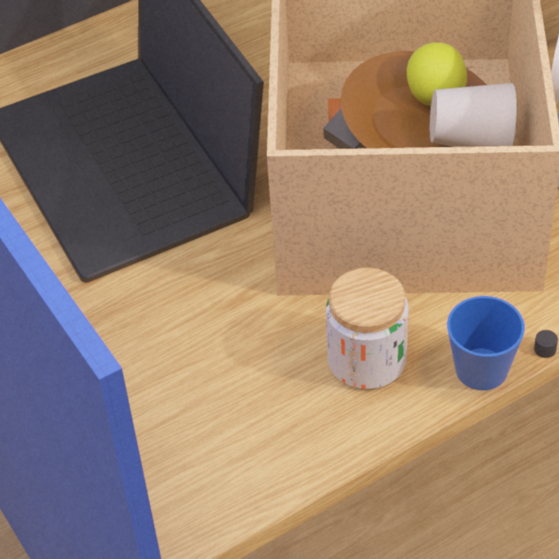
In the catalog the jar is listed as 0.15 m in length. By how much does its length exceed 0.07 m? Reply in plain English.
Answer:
It works out to 0.08 m.
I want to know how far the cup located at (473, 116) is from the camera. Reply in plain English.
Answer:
The depth is 1.95 m.
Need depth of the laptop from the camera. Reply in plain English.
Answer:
It's 2.14 m away.
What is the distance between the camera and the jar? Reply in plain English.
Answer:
The depth is 1.77 m.
